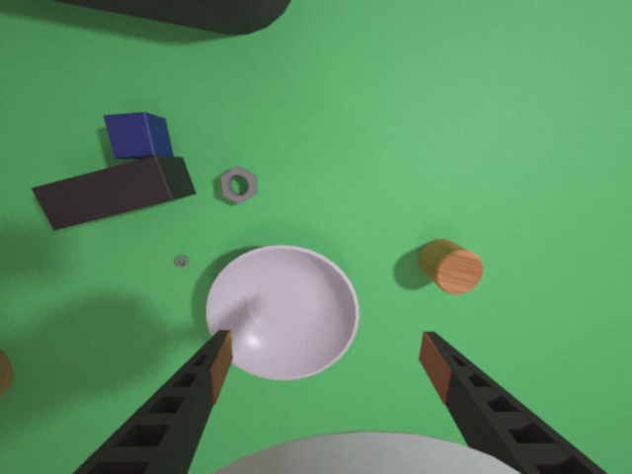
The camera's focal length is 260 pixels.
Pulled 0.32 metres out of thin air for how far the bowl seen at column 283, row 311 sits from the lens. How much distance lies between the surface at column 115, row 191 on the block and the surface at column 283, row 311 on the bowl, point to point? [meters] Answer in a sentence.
Taking depth into account, the surface at column 115, row 191 on the block and the surface at column 283, row 311 on the bowl are 0.164 metres apart.

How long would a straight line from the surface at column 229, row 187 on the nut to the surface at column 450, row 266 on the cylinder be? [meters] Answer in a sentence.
The distance from the surface at column 229, row 187 on the nut to the surface at column 450, row 266 on the cylinder is 0.188 metres.

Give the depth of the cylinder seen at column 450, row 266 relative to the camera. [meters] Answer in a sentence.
The range from the camera to the cylinder seen at column 450, row 266 is 0.208 metres.

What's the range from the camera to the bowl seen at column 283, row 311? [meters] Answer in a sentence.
The distance between the lens and the bowl seen at column 283, row 311 is 0.249 metres.

